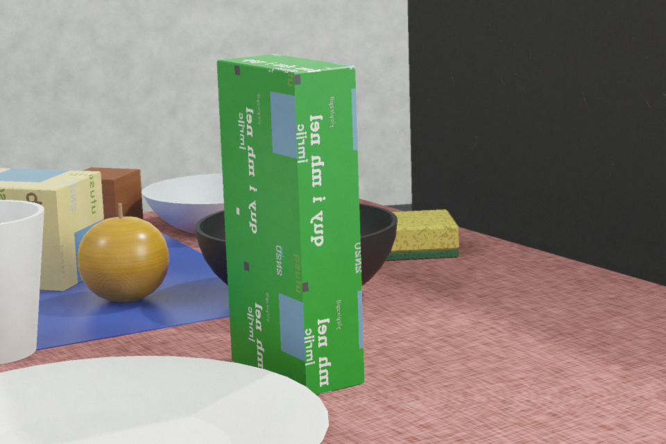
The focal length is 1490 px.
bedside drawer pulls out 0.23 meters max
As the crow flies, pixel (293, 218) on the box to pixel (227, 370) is 0.093 meters.
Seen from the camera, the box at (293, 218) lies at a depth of 0.802 meters.
